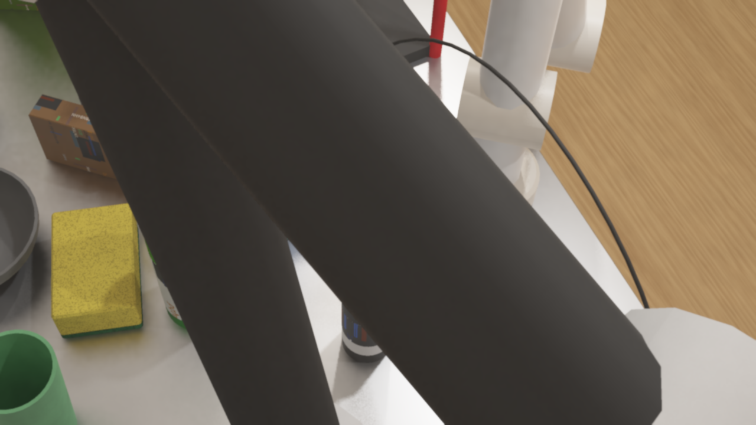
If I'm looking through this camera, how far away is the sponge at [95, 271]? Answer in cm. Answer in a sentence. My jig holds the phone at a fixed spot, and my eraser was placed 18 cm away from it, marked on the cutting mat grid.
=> The distance between the lens and the sponge at [95, 271] is 88 cm.
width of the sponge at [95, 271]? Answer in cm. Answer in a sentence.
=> Edge to edge, the sponge at [95, 271] spans 7.4 cm.
